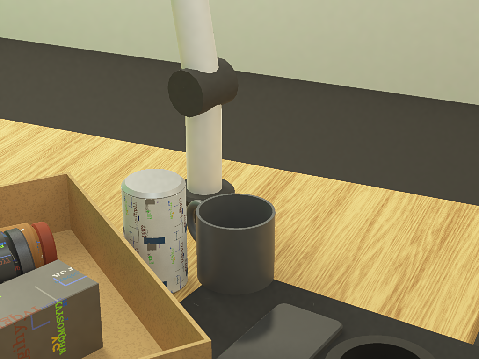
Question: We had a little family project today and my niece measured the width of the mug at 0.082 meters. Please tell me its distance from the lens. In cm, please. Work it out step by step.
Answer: Physical size = 8.2 cm (your figure)
Edge pixels: (196, 244), (274, 244)
Size in the image = 274 - 196 = 78 px
Focal length: about 1020 px
Distance from the camera = focal length * physical size / size in the image = 1020 * 8.2 / 78 = 107.2 cm
